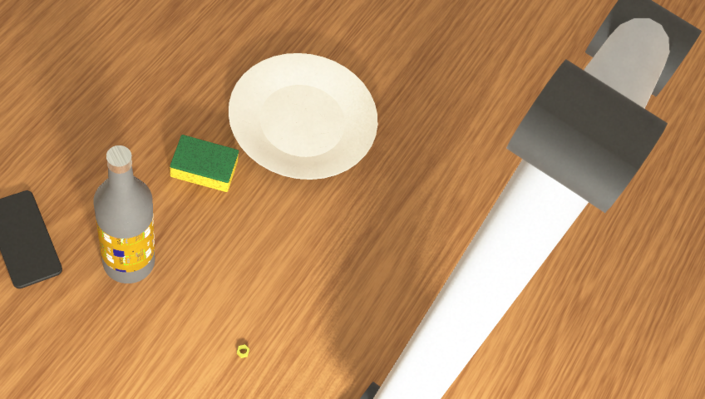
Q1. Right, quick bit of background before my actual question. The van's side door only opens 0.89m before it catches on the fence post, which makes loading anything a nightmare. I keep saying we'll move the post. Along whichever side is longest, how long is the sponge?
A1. 0.1m

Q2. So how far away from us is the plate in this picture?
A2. 1.62m

